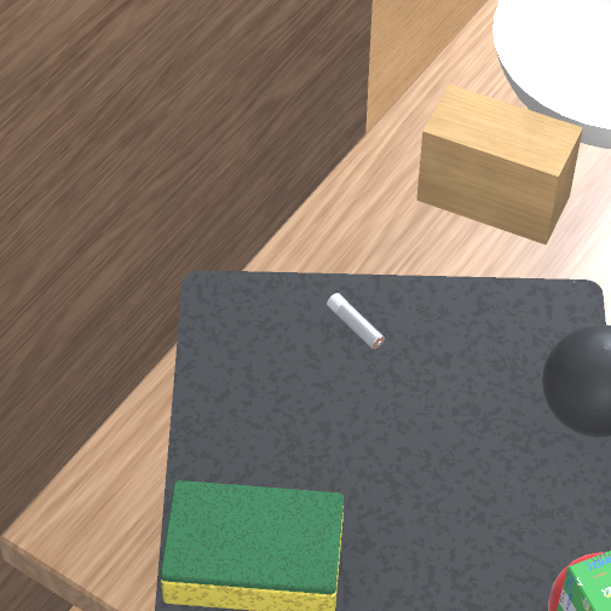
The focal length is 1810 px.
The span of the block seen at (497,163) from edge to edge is 10 cm.
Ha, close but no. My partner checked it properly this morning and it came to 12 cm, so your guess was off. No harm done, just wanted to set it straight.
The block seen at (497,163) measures 12 cm across.
